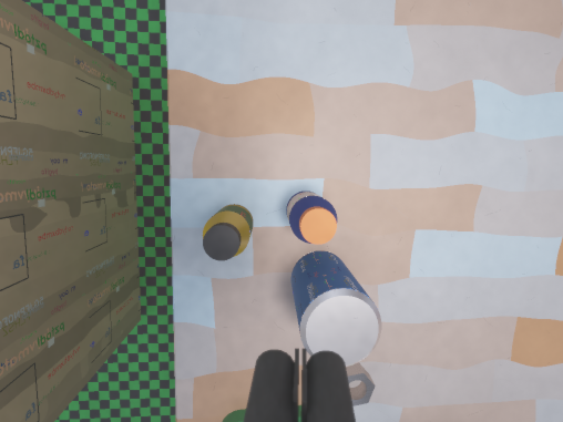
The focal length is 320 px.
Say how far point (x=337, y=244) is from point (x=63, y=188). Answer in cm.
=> Close to 65.5 centimetres.
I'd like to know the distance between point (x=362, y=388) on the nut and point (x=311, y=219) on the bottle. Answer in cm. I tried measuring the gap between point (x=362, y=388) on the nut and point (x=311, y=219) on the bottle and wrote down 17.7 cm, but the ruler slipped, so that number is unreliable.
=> About 24.8 centimetres.
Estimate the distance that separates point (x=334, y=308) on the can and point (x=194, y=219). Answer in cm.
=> They're about 18.7 centimetres apart.
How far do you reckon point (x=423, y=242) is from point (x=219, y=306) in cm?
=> Roughly 24.9 centimetres.
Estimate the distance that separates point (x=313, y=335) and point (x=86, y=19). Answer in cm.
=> About 122.7 centimetres, straight-line.
